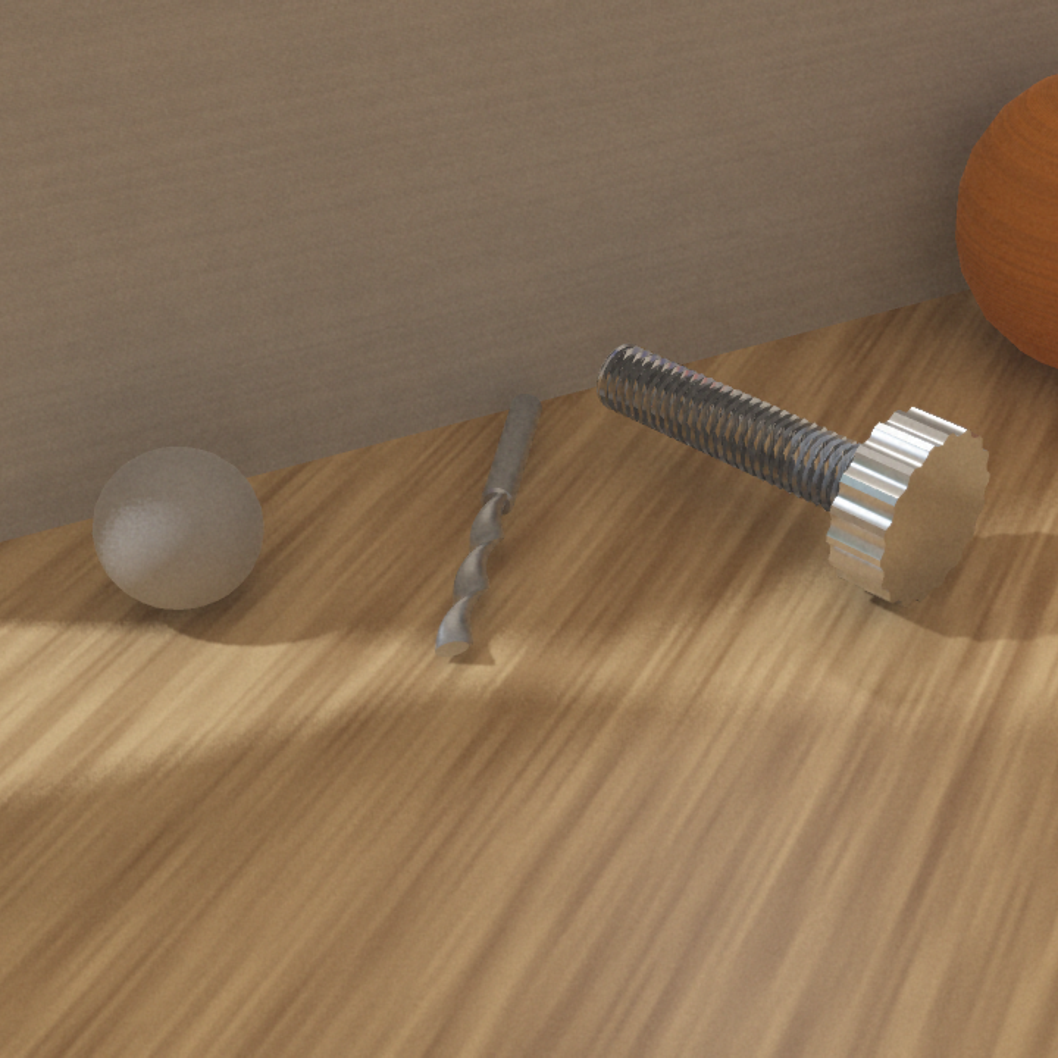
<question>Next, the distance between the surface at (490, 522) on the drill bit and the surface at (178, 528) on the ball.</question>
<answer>66 millimetres.</answer>
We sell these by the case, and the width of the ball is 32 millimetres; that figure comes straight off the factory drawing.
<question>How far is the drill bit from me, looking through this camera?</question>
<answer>411 millimetres.</answer>
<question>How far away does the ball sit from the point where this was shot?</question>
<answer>369 millimetres.</answer>
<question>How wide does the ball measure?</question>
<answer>32 millimetres.</answer>
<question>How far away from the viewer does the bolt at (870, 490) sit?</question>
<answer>378 millimetres.</answer>
